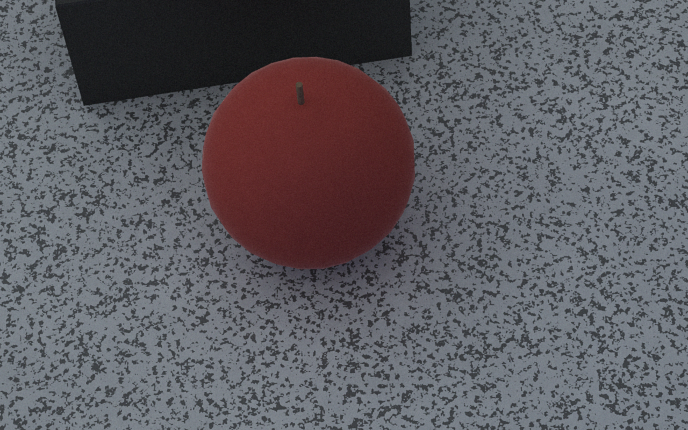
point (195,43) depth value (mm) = 716
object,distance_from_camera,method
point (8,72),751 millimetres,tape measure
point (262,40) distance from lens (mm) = 720
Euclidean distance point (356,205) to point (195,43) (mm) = 121
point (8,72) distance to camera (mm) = 751
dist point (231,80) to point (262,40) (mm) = 27
